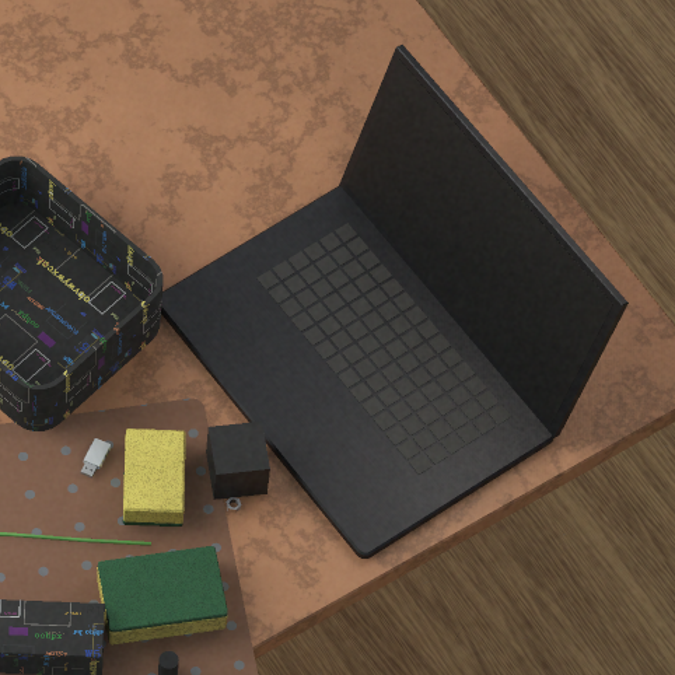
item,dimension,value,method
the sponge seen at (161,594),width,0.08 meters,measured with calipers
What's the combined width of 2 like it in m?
That comes to 0.16 meters.
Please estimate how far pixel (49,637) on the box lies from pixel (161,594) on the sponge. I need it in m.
The Euclidean distance from pixel (49,637) on the box to pixel (161,594) on the sponge measures 0.12 meters.
